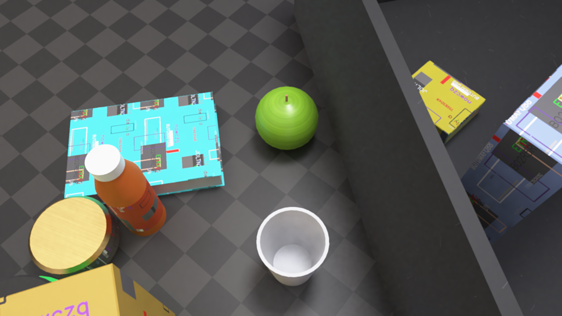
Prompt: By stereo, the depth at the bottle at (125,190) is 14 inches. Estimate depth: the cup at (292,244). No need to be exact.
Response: 17 inches

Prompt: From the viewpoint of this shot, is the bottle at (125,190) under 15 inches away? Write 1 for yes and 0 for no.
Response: 1

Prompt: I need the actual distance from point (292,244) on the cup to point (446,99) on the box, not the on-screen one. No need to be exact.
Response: 9 inches

